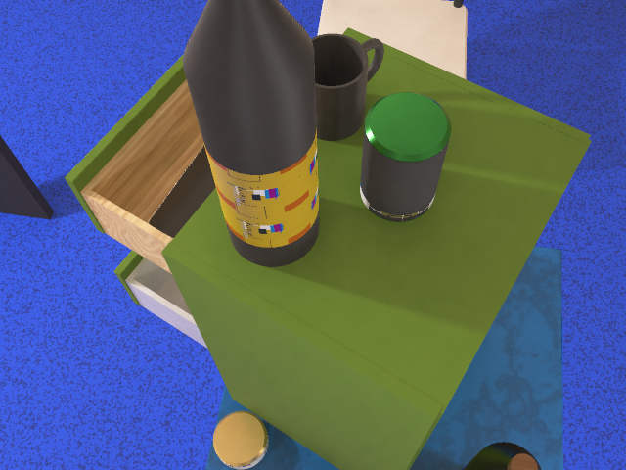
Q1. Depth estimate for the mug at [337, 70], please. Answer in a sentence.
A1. The z-distance from the camera to the mug at [337, 70] is 70 centimeters.

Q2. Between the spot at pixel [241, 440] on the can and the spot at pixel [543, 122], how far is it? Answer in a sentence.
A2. Between the spot at pixel [241, 440] on the can and the spot at pixel [543, 122], the distance is 65.4 centimeters.

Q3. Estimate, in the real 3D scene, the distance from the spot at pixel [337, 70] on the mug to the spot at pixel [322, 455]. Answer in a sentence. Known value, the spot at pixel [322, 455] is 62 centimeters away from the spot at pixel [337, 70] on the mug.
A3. The direct distance between the spot at pixel [337, 70] on the mug and the spot at pixel [322, 455] works out to 62 centimeters.

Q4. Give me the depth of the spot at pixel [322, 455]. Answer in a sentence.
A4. Seen from the camera, the spot at pixel [322, 455] lies at a depth of 104.5 centimeters.

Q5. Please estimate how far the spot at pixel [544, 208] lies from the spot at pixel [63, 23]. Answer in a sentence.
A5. The straight-line distance between the spot at pixel [544, 208] and the spot at pixel [63, 23] is 251.8 centimeters.

